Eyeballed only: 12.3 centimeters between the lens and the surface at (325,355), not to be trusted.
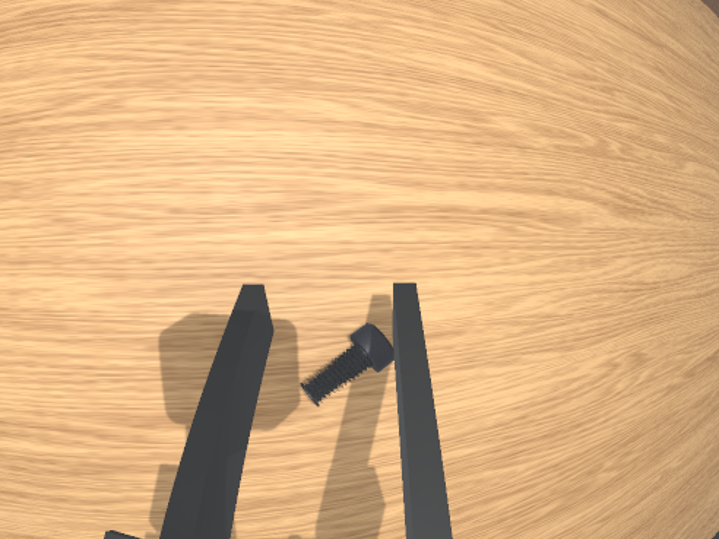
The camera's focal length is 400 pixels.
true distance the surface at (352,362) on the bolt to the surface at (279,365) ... 3 centimeters
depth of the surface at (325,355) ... 16 centimeters
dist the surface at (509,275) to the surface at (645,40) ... 27.7 centimeters
